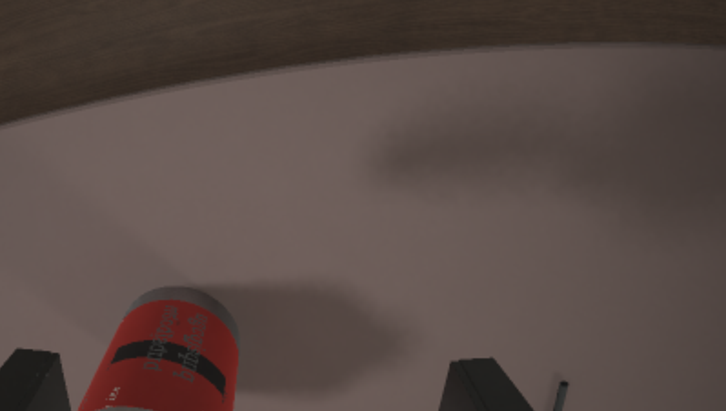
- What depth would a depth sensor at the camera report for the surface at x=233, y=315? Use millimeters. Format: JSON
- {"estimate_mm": 259}
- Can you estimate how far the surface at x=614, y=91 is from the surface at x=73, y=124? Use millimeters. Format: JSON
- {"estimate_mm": 276}
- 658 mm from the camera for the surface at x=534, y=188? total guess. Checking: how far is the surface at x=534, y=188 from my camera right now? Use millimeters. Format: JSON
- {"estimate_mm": 264}
